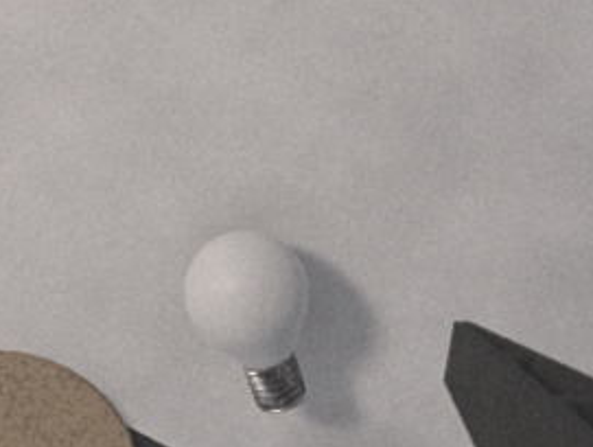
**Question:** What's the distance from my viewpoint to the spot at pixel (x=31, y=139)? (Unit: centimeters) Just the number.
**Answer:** 21.4

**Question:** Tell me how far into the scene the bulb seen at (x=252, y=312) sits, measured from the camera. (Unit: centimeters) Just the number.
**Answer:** 20.4

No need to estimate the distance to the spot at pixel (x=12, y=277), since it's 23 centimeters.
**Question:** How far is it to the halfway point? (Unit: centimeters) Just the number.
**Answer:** 11.5

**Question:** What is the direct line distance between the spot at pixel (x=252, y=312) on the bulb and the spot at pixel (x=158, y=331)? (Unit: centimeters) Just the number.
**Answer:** 5.2

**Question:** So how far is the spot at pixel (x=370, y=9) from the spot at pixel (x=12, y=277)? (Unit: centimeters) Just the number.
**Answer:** 14.1

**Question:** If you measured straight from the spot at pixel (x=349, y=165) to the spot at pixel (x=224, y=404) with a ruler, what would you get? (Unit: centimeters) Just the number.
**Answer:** 9.4

